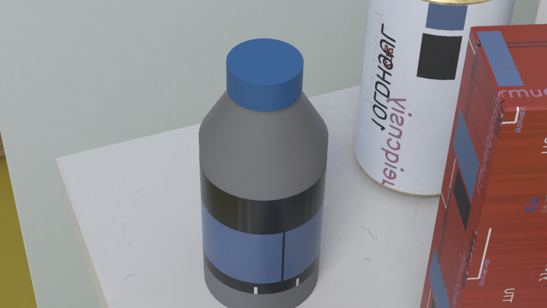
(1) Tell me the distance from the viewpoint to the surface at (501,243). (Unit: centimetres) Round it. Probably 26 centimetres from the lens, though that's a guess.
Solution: Approximately 31 centimetres.
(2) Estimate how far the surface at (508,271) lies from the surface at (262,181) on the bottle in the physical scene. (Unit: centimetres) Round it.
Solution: About 11 centimetres, straight-line.
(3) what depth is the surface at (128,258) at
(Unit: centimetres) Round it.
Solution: Close to 48 centimetres.
